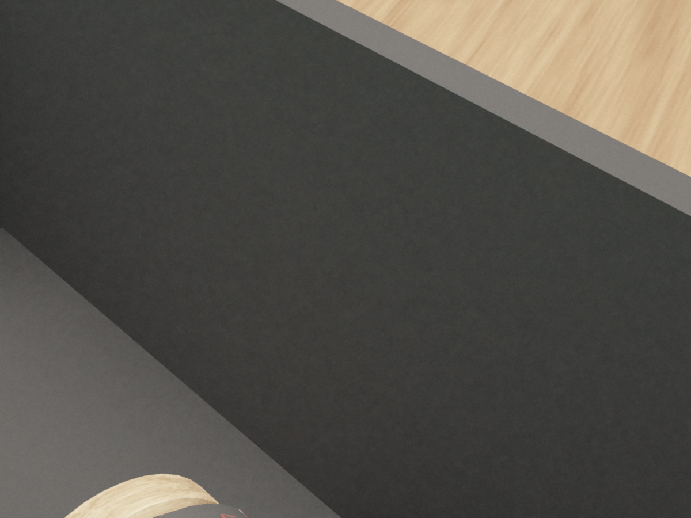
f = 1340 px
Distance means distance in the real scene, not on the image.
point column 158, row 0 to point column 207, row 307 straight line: 103 mm
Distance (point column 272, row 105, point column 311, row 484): 132 mm
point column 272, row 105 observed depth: 344 mm
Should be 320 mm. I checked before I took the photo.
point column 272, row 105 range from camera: 320 mm
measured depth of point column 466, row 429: 313 mm
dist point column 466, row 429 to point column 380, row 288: 39 mm
